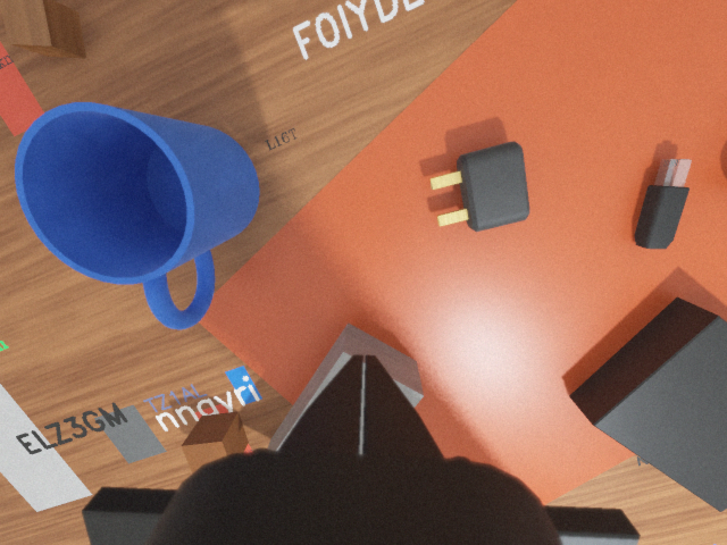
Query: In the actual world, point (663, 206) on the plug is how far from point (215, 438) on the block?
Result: That's roughly 0.32 m.
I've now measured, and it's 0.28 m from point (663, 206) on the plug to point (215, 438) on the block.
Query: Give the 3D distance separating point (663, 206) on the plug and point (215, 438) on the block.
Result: According to the information above, 0.28 m.
